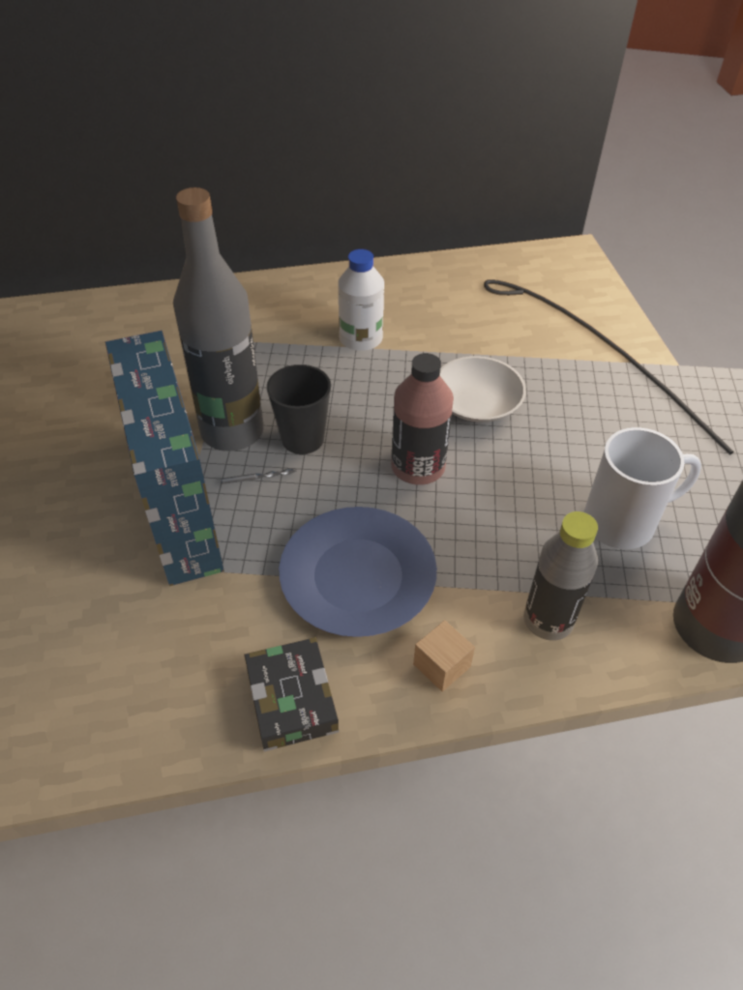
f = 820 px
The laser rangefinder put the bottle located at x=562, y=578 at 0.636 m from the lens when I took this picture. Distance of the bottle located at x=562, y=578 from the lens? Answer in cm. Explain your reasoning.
Distance from the camera = 63.6 cm, as given
No estimate is needed, so the answer is 63.6 cm.
